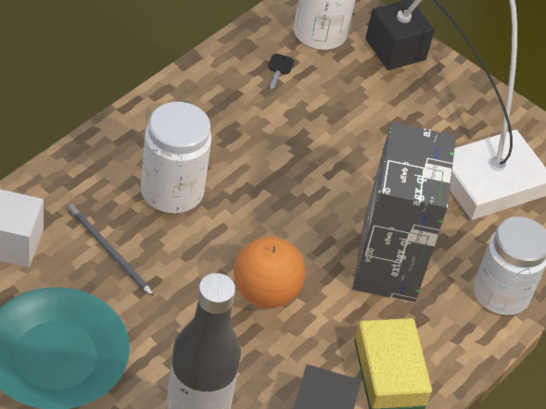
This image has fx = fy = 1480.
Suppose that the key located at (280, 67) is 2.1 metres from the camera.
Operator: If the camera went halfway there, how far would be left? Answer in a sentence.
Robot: Going by the figure you gave, it's 1.05 metres.
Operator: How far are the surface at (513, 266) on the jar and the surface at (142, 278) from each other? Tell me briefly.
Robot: Straight line: 0.45 metres.
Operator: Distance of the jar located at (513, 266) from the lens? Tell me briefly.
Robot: Depth: 1.8 metres.
